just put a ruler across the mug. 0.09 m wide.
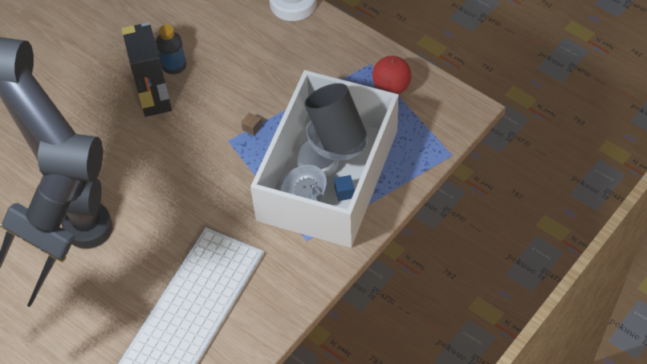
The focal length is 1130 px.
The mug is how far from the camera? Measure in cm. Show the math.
True size = 9.0 cm (as stated)
Endpoints: (314, 128), (356, 109)
Size in pixels = sqrt((356 - 314)^2 + (128 - 109)^2) = 46 px
Distance from the camera = focal length * true size / size in pixels = 1130 * 9.0 / 46 = 221.1 cm
